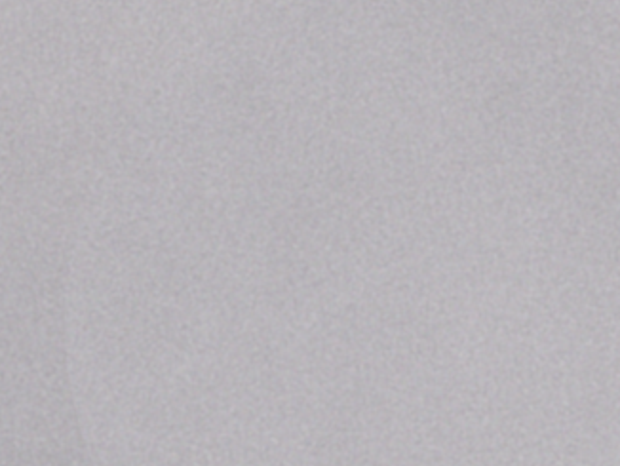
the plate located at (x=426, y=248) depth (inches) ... 14.7
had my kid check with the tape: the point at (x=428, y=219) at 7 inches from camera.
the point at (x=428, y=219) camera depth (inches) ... 7
